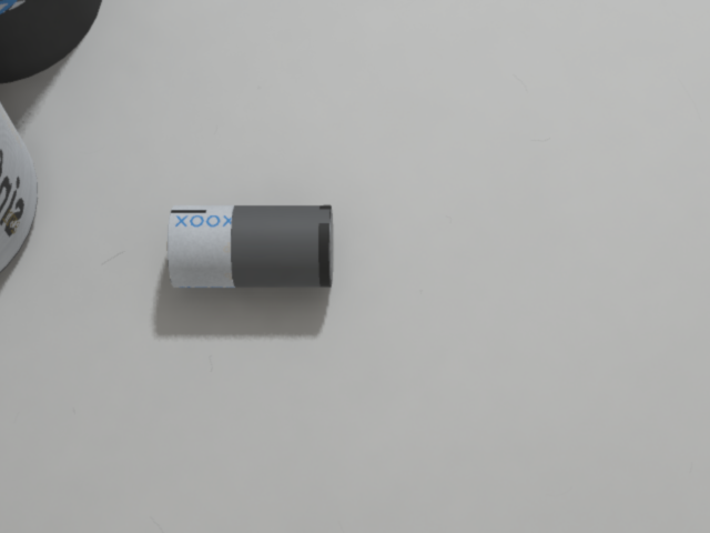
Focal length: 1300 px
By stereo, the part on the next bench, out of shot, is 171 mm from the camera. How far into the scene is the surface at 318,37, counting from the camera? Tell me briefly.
About 454 mm from the camera.
